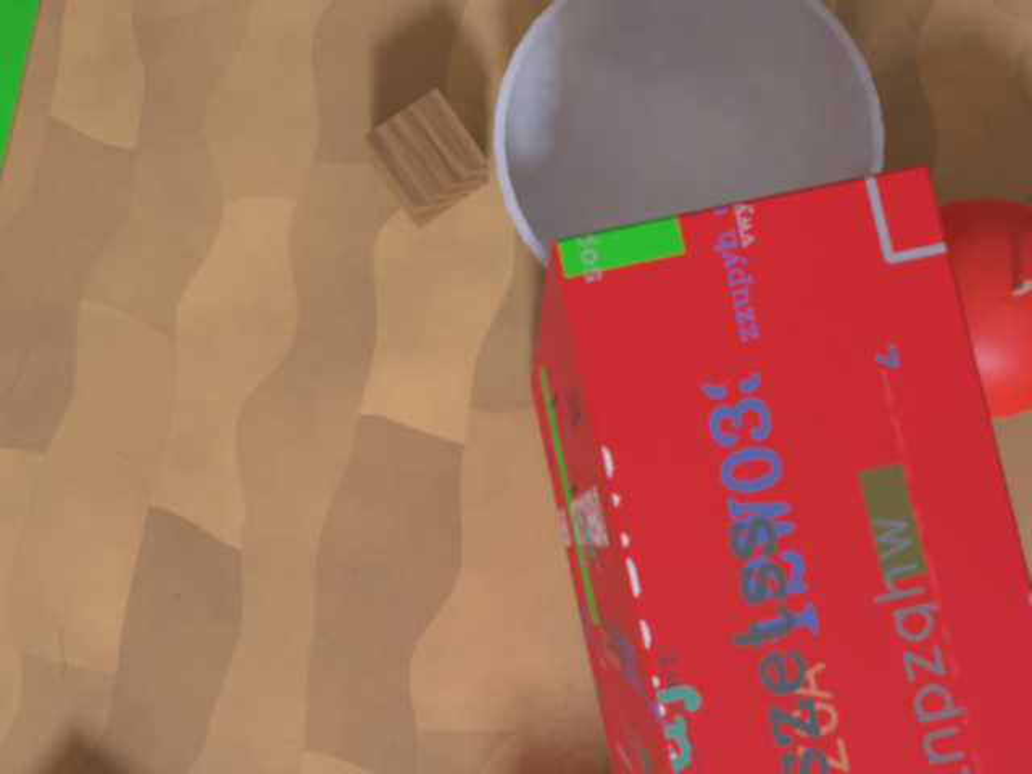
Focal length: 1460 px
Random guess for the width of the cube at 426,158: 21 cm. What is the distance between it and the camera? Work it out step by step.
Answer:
Real size: about 2.8 cm
Edges: (388, 185), (466, 131)
Size in pixels = sqrt((466 - 388)^2 + (185 - 131)^2) = 95 px
Depth = focal length * real size / size in pixels = 1460 * 2.8 / 95 = 43.0 cm
